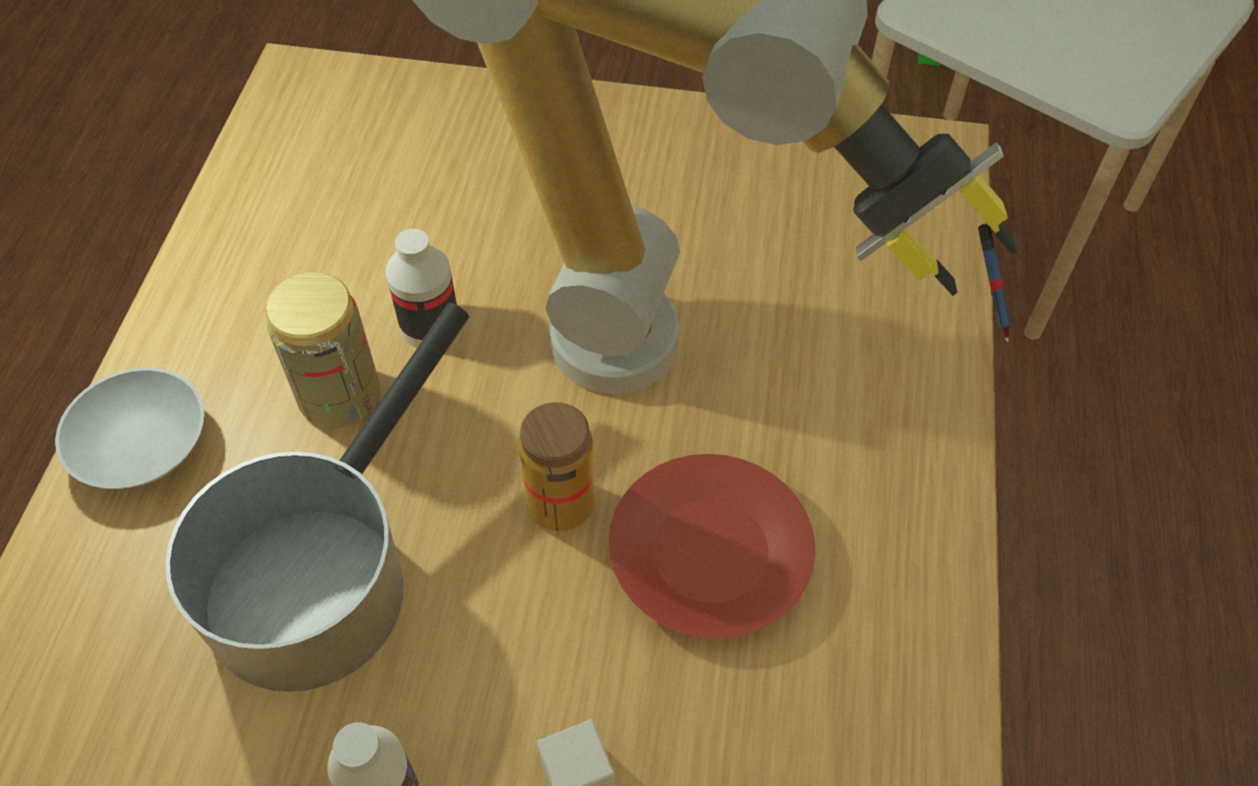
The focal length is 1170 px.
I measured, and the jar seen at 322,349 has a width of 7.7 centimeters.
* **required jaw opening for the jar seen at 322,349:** 7.7 centimeters.
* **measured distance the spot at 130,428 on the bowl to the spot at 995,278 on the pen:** 81 centimeters.
